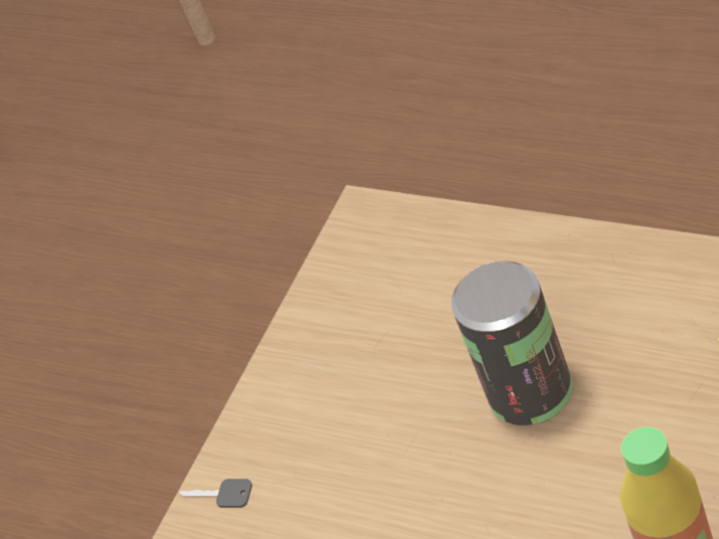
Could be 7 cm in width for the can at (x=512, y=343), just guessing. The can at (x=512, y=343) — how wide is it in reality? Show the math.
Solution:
Distance ≈ 169.2 cm
Edge pixels: (470, 358), (554, 328)
Size in the image = √((554 - 470)² + (358 - 328)²) = 89 px
Focal length ≈ 2320 px
Physical size = distance · size in the image / focal length = 169.2 · 89 / 2320 = 6.5 cm
